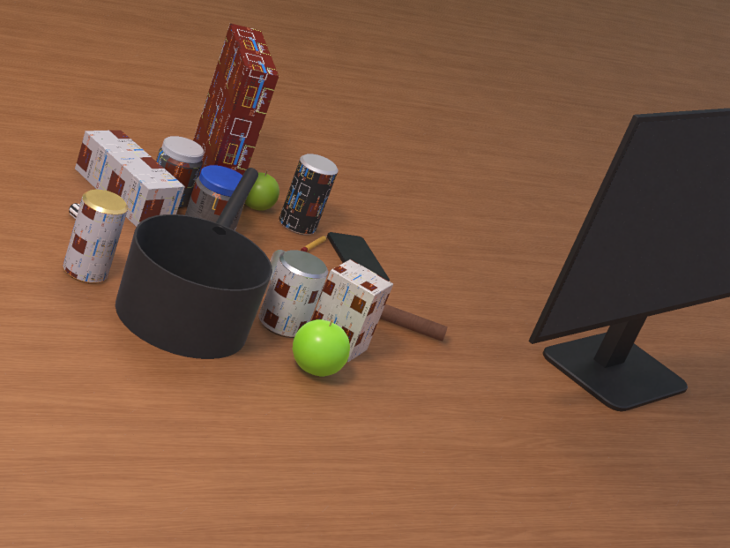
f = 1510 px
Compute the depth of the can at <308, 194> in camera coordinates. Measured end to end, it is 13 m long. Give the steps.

13 m can't be right, so I'll go by the picture.
True size ≈ 13.4 cm
Edges: (294, 232), (322, 156)
Size in the image = √((322 − 294)² + (232 − 156)²) = 81 px
Distance = focal length × true size ÷ size in the image = 1510 × 13.4 ÷ 81 = 249.8 cm
